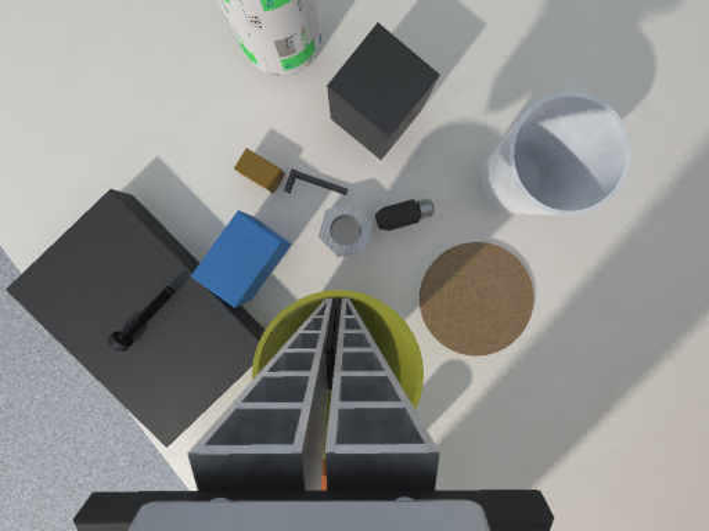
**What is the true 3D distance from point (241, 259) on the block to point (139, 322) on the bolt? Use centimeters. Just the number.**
8.8

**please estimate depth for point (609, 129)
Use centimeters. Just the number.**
21

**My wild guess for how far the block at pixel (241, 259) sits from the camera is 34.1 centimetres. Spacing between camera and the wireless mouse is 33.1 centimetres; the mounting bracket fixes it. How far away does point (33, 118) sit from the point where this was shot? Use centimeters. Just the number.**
26.9

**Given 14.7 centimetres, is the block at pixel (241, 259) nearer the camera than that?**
no

